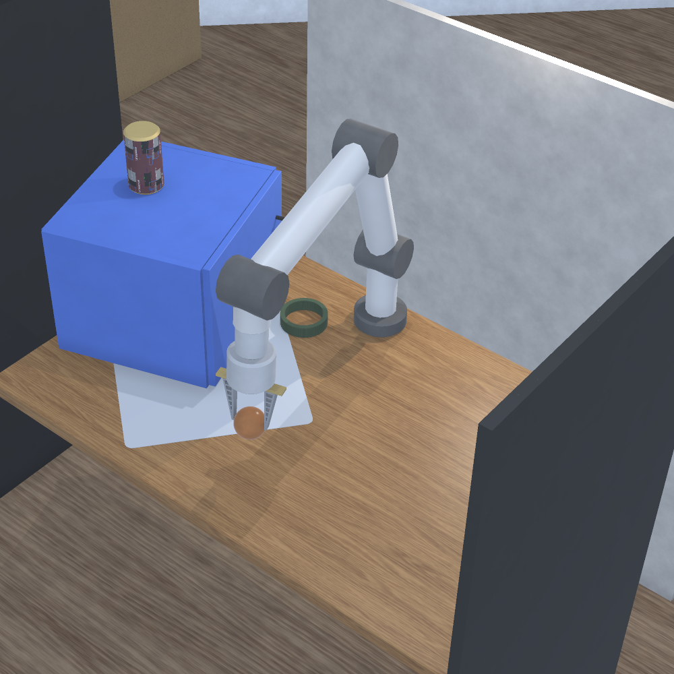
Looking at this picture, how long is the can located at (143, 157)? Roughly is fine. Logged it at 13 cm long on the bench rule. 13 cm
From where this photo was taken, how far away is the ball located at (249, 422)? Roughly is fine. about 218 cm
